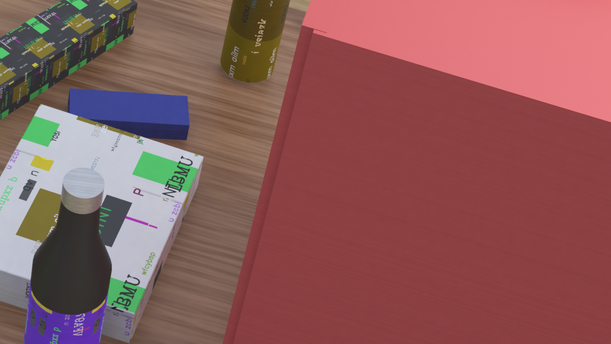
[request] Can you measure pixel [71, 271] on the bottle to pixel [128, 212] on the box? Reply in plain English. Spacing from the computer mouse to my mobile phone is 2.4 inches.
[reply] The distance from pixel [71, 271] on the bottle to pixel [128, 212] on the box is 8.3 inches.
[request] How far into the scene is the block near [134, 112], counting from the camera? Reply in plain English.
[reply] Relative to the camera, the block near [134, 112] sits at a depth of 62.8 inches.
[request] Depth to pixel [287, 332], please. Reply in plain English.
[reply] Pixel [287, 332] has a depth from the camera of 51.5 inches.
